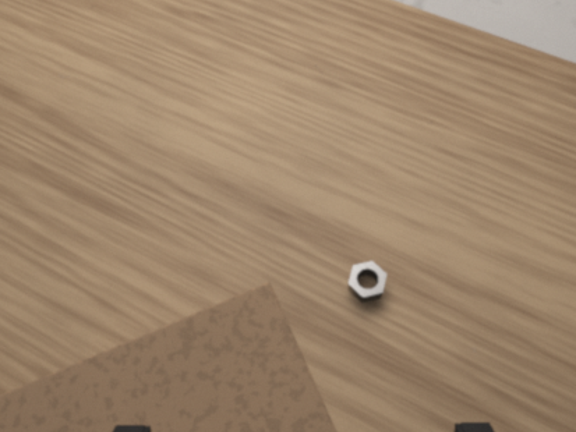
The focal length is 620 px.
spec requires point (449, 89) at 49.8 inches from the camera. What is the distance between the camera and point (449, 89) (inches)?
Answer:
The camera sees point (449, 89) at a depth of 10.9 inches.
